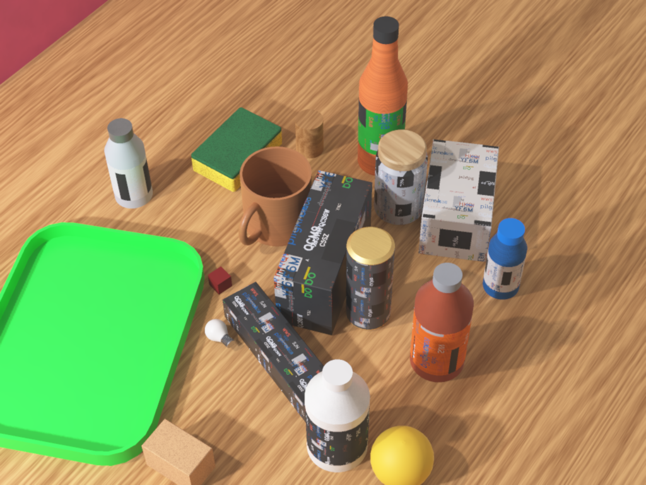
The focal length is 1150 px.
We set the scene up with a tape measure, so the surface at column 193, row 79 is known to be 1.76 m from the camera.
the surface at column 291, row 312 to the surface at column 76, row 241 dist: 0.33 m.
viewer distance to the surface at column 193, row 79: 1.76 m.
